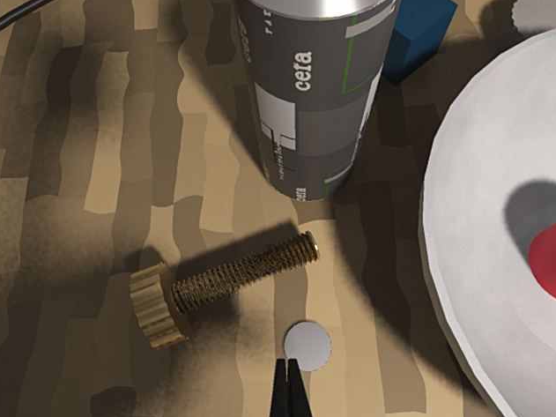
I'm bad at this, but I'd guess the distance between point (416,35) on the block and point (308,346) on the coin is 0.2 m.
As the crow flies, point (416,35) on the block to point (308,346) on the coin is 0.17 m.
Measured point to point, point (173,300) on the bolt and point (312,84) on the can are 0.11 m apart.
